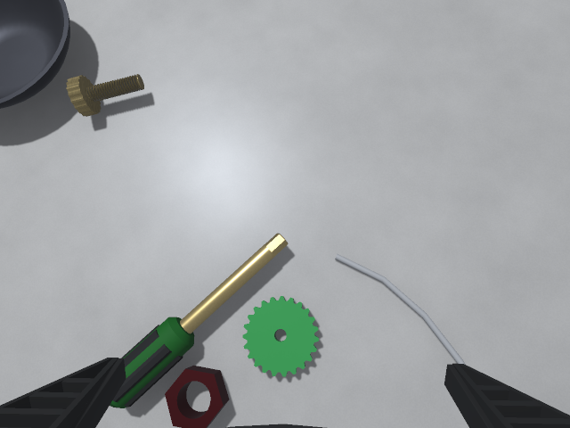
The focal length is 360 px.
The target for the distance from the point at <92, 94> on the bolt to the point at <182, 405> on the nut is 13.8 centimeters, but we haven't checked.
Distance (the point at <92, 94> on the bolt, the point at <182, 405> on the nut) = 18.9 centimeters
